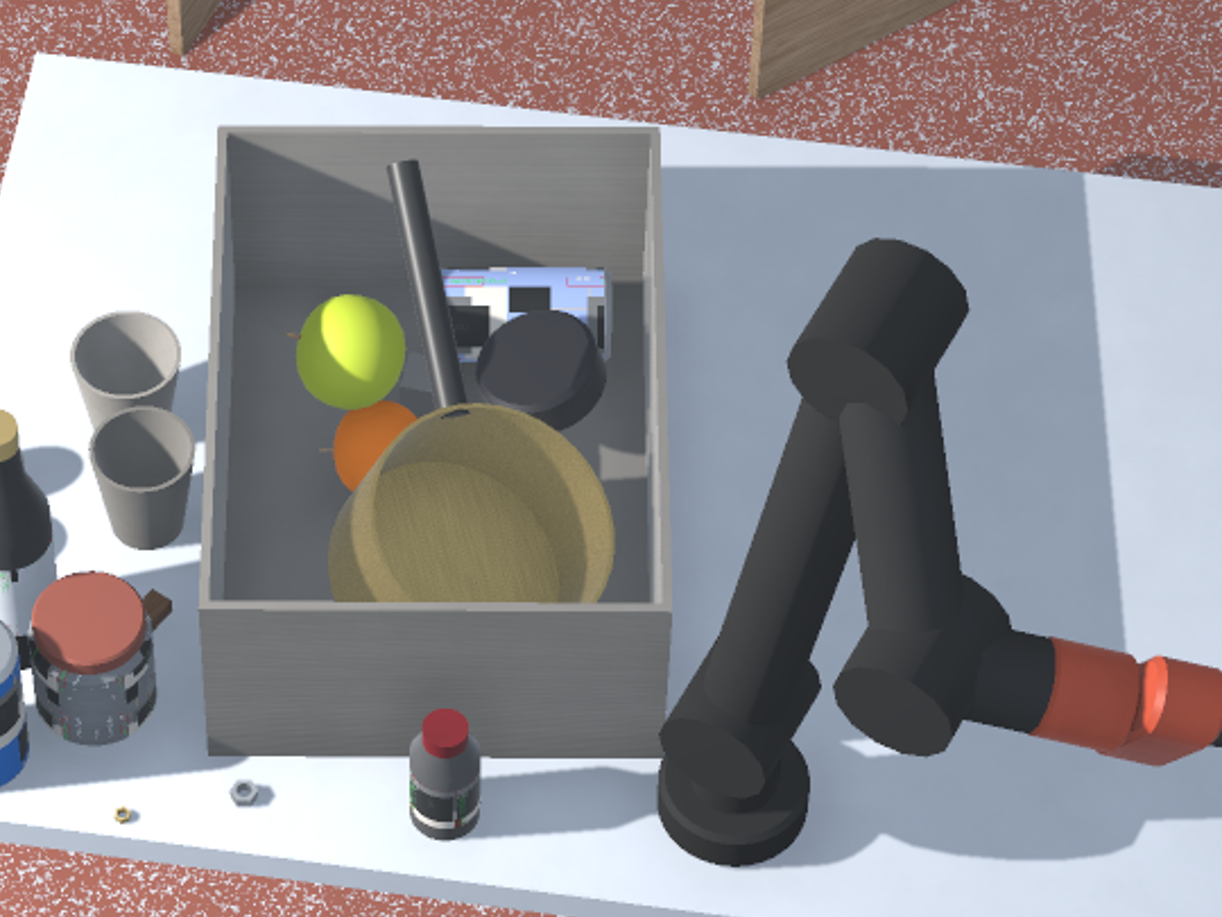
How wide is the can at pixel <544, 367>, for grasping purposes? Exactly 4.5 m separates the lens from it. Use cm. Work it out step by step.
Distance = 450.0 cm (given)
Opposite edges: (486, 342), (602, 387)
Size in the image = √((602 − 486)² + (387 − 342)²) = 124 px
Focal length ≈ 5080 px
True size = distance × size in the image / focal length = 450.0 × 124 / 5080 = 11.0 cm
